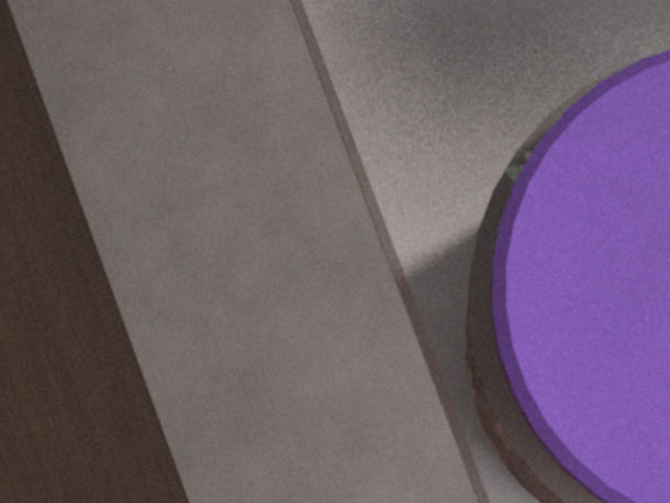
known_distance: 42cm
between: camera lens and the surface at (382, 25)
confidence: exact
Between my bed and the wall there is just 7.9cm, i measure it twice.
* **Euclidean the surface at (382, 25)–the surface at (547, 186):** 13.1cm
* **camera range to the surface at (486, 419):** 36cm
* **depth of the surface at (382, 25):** 42cm
